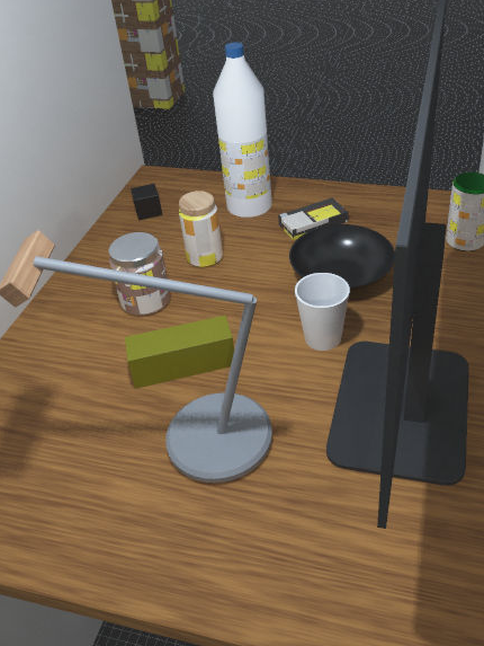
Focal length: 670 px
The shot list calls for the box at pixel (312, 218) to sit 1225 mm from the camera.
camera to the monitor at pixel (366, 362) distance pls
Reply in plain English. It's roughly 949 mm from the lens.
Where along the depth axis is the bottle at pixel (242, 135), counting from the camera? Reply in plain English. 1153 mm.
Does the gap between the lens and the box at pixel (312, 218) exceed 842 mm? Yes
